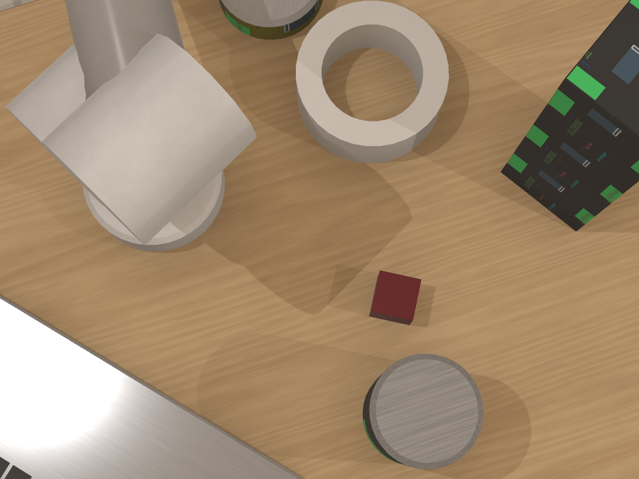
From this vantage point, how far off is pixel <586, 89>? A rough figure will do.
Around 0.61 m.
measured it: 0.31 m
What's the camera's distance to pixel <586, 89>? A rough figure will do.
0.31 m.
